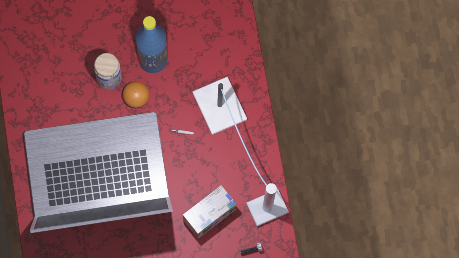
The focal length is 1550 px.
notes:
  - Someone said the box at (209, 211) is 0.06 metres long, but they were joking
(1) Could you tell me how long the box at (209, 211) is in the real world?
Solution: 0.13 metres.
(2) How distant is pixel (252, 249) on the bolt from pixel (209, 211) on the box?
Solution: 0.15 metres.
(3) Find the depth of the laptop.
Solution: 3.97 metres.
